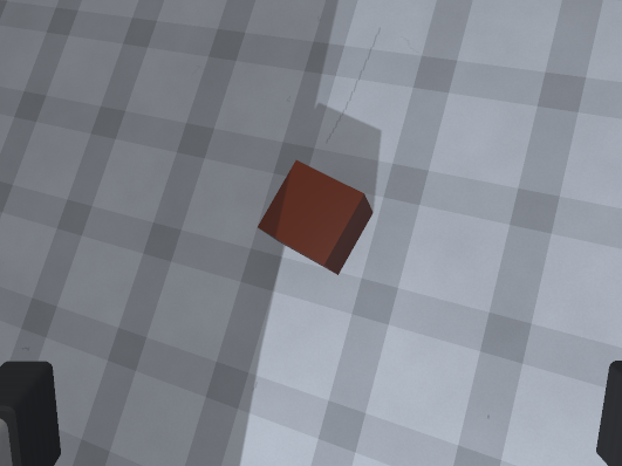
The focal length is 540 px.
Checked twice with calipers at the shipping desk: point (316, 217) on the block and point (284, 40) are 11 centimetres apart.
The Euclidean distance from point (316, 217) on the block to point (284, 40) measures 11 centimetres.
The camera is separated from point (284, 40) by 27.7 centimetres.
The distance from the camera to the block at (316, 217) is 22 centimetres.
